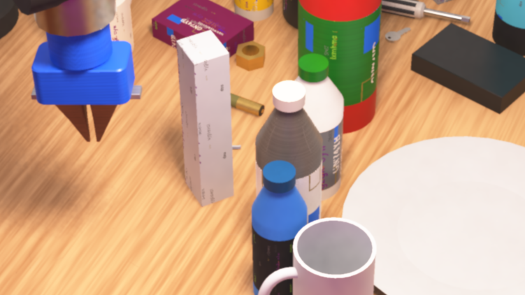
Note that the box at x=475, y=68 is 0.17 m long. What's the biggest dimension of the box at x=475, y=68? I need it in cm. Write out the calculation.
True size ≈ 17.0 cm, as given
No estimate is needed, so the answer is 17.0 cm.
